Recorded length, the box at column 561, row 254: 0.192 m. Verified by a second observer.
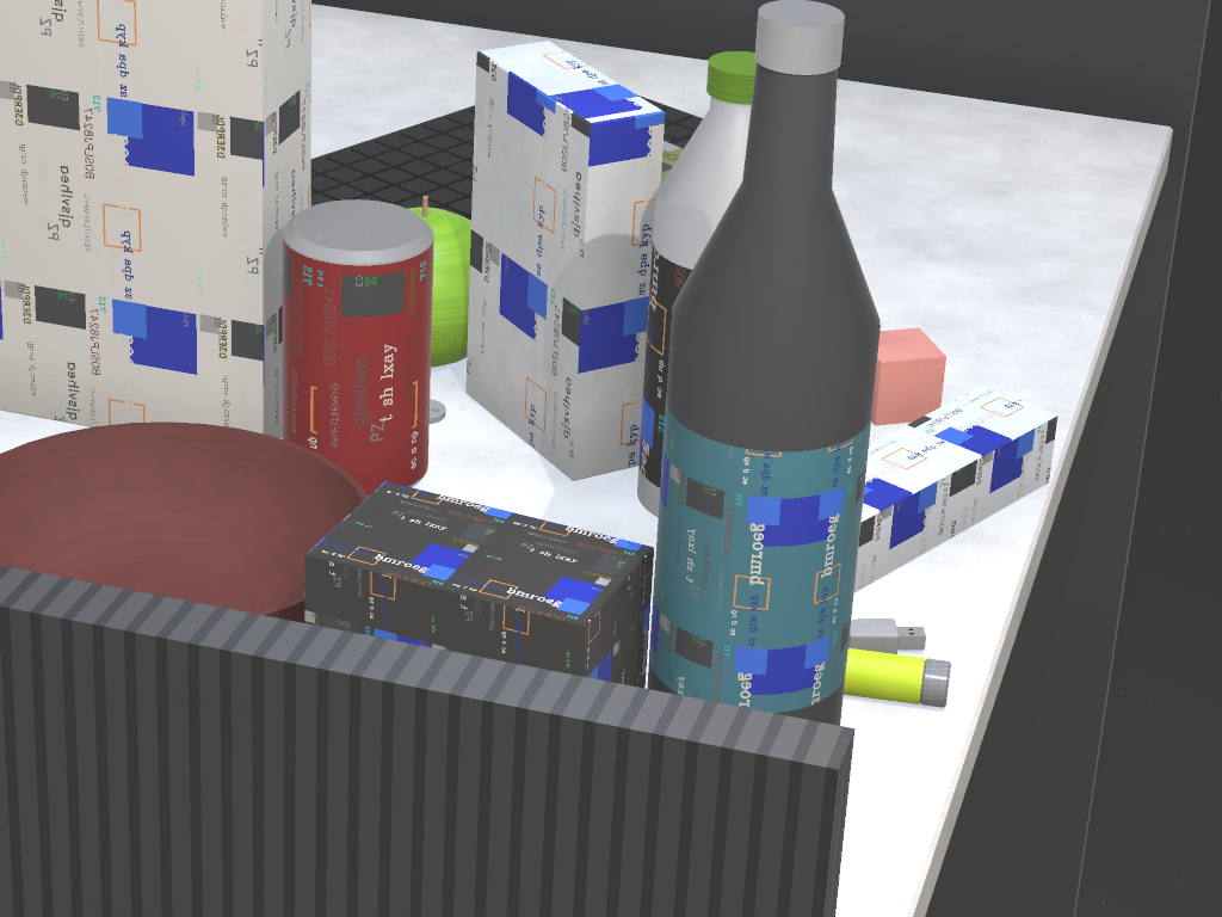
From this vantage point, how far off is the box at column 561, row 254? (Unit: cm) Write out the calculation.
Physical span ~ 19.2 cm (given)
Edge pixels: (558, 468), (571, 55)
Apparent span = sqrt((571 - 558)**2 + (468 - 55)**2) = 413 px
Focal length ~ 2990 px
Depth = focal length * physical span / apparent span = 2990 * 19.2 / 413 = 139.0 cm
